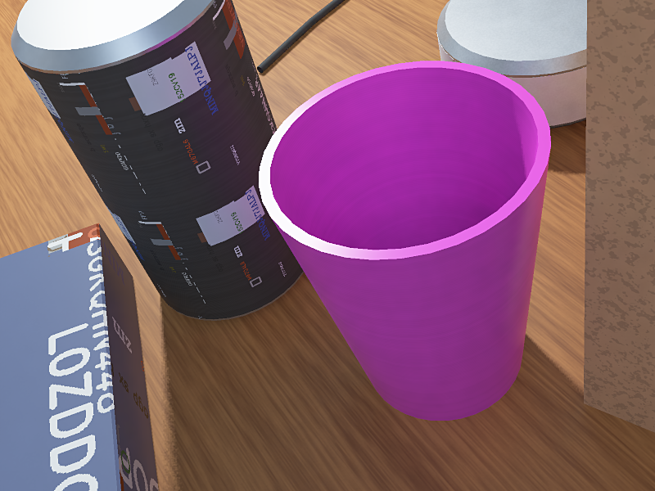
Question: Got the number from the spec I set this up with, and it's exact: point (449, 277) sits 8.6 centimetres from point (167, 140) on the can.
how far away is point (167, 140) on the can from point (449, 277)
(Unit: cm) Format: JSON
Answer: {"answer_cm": 8.6}

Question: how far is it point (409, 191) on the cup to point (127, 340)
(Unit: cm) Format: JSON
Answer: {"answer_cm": 10.1}

